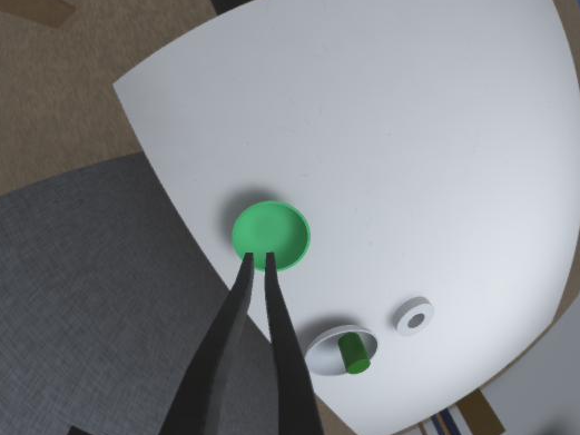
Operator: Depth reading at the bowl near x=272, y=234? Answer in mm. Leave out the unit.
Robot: 276
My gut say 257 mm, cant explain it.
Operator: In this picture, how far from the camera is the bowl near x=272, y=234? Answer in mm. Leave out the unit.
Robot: 276
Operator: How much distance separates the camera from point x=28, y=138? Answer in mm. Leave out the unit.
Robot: 859
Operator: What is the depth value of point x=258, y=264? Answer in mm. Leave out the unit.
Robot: 271
